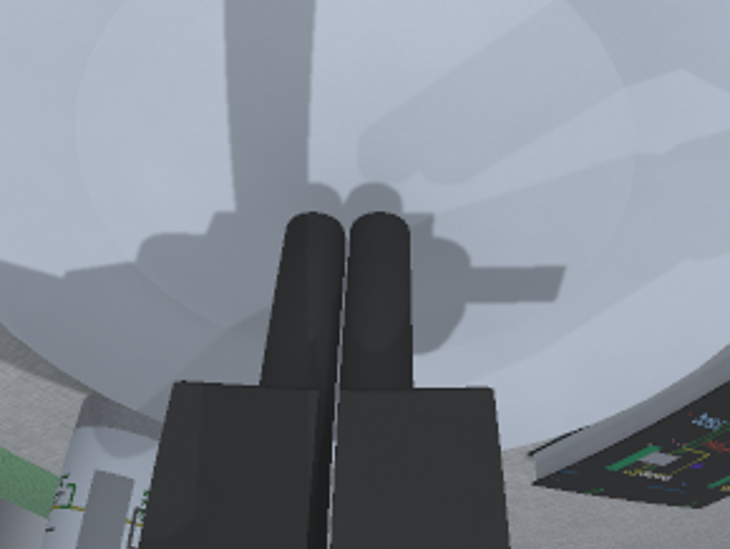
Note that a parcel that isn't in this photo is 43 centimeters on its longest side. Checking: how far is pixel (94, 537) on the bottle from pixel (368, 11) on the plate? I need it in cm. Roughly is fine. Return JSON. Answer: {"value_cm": 18}
